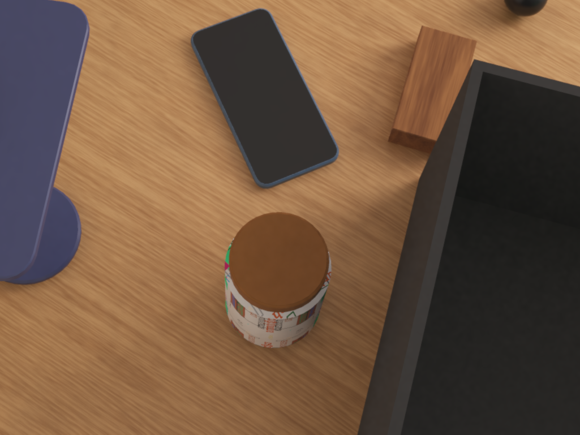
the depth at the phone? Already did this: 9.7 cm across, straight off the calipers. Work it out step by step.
True span = 9.7 cm, as given
Endpoints: (224, 115), (303, 78)
Apparent span = sqrt((303 - 224)^2 + (115 - 78)^2) = 87 px
Focal length: about 1060 px
Distance = focal length * true span / apparent span = 1060 * 9.7 / 87 = 118.2 cm
